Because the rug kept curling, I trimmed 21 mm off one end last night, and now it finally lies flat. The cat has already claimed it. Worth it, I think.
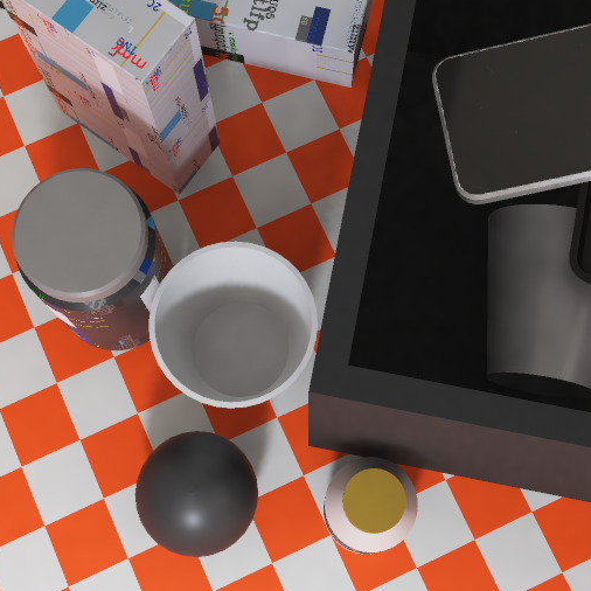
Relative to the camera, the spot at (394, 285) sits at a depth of 733 mm.
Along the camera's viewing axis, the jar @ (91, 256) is 599 mm out.
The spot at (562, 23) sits 689 mm from the camera.
